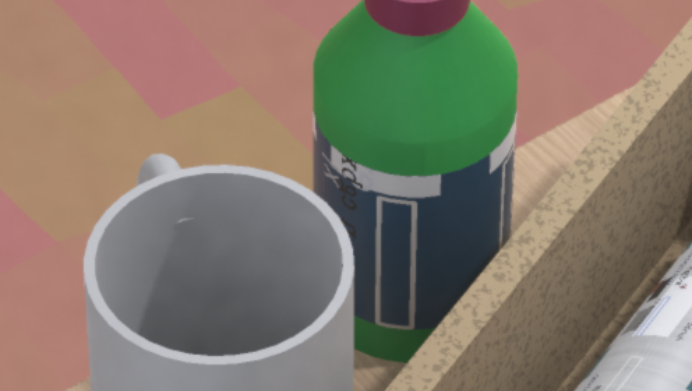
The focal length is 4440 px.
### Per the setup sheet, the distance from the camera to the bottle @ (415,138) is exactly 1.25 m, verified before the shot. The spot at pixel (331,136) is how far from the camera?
1.27 m

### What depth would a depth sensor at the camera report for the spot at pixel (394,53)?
1.24 m

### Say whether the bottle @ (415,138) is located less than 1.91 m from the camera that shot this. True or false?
true

